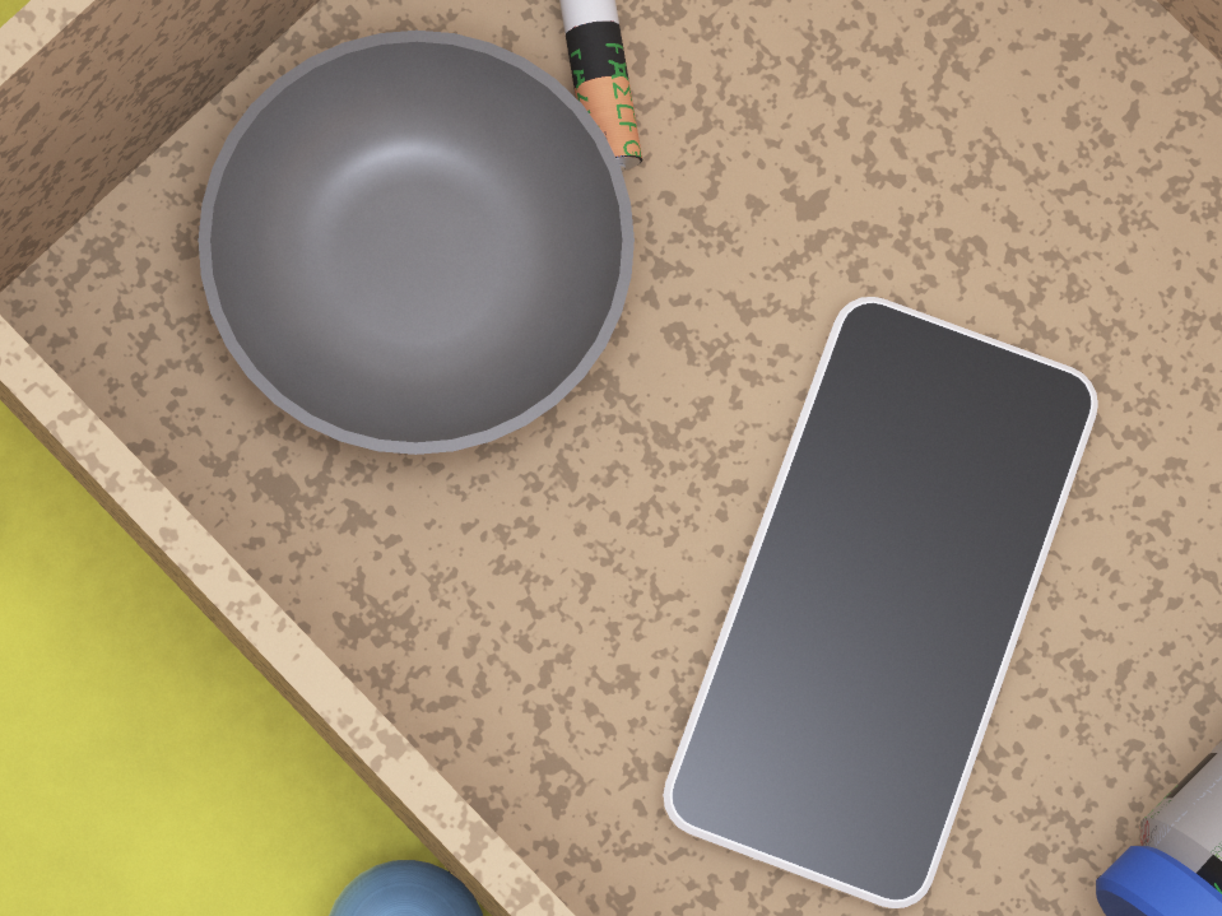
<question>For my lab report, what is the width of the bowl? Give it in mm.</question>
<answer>108 mm</answer>
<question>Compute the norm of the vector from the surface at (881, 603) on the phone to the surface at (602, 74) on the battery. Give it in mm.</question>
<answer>152 mm</answer>
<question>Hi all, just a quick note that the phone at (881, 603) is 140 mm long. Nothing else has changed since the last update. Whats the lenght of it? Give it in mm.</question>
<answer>140 mm</answer>
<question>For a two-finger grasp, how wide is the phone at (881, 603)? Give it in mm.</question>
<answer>67 mm</answer>
